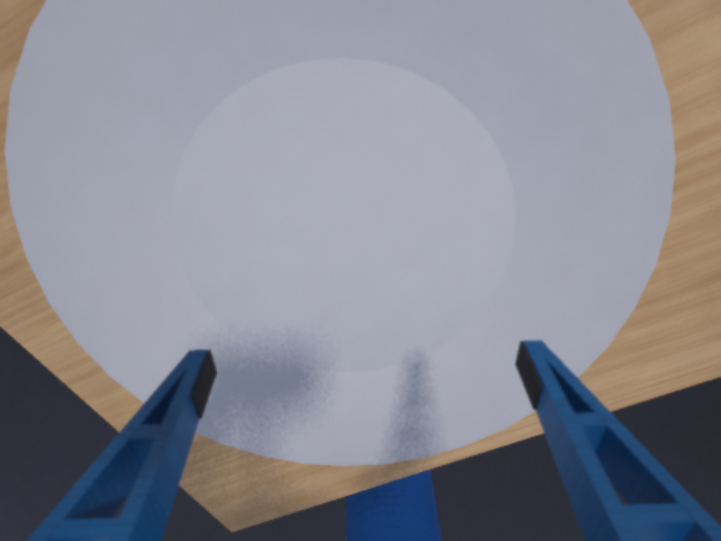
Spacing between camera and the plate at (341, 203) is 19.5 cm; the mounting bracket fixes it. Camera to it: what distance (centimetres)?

19.5 cm.

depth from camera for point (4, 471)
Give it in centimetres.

157.8 cm.

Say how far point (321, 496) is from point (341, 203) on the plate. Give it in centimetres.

20.8 cm.

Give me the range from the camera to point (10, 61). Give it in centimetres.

17.1 cm.

